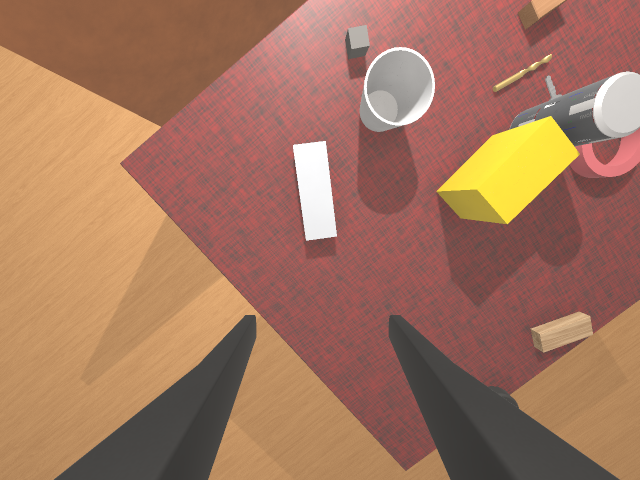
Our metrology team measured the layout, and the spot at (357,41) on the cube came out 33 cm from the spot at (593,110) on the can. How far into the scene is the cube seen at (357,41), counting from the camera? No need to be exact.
40 cm
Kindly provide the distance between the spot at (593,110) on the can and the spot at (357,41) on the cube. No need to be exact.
33 cm
